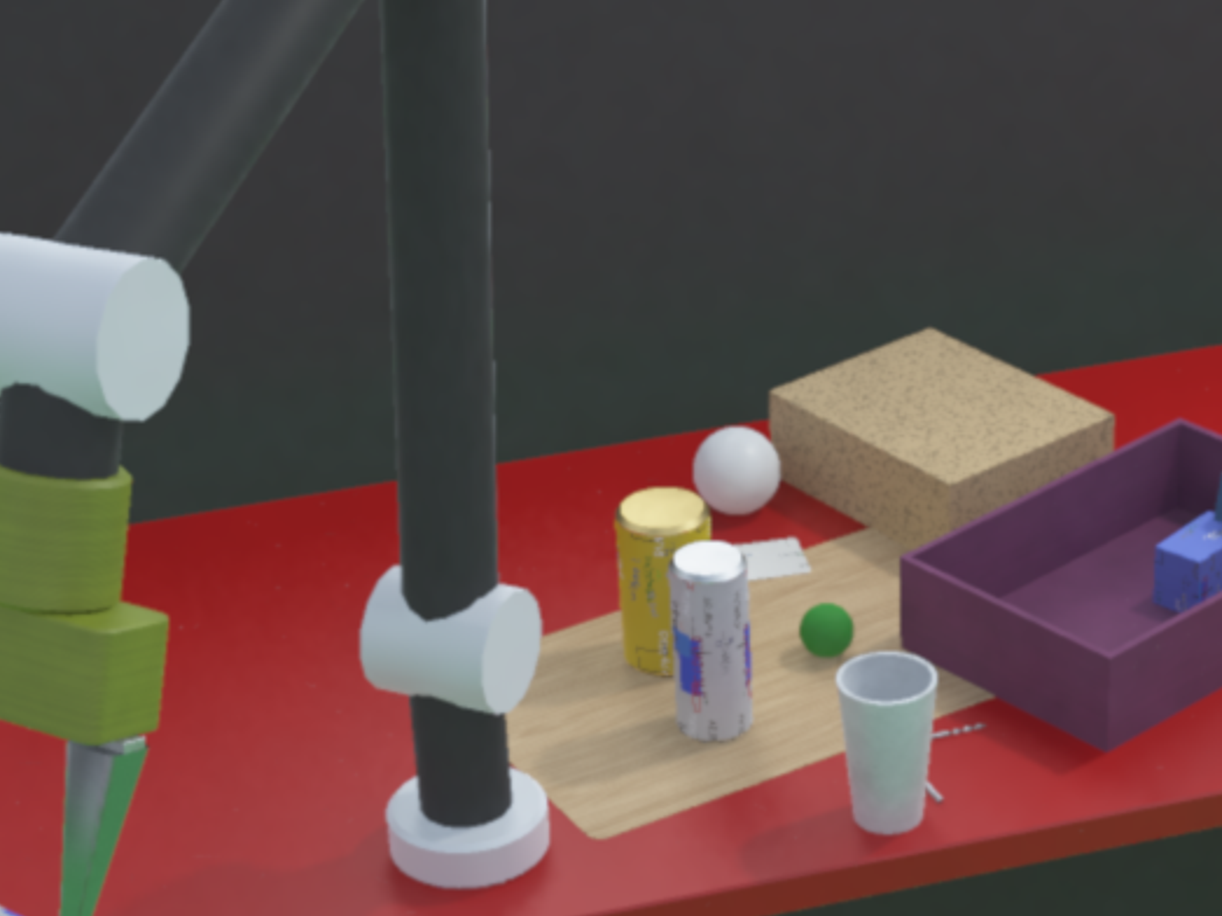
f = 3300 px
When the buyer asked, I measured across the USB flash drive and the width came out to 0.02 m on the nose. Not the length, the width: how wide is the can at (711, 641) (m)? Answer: Looks like 0.05 m.
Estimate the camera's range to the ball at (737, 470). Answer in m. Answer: Somewhere near 2.52 m.
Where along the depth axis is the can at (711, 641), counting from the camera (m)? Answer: Estimated at 2.23 m.
